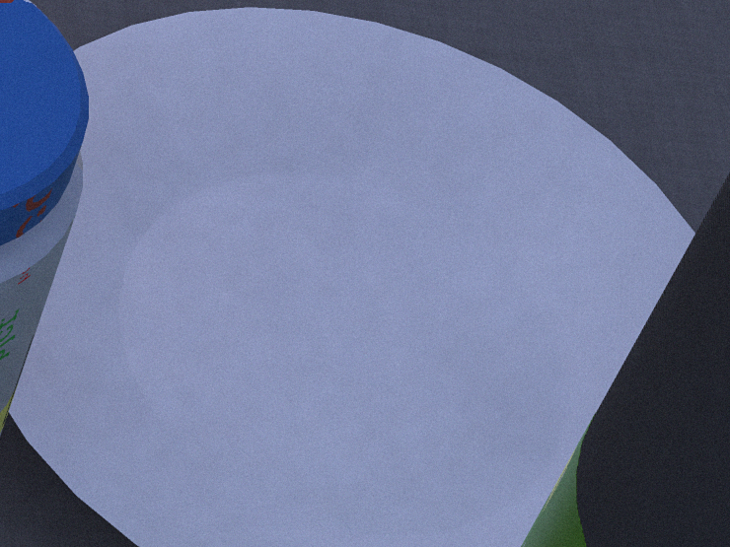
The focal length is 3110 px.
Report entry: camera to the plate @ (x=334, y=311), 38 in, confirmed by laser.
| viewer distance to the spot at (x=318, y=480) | 36 in |
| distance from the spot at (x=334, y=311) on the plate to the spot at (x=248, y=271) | 1 in |
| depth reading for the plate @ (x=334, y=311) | 38 in |
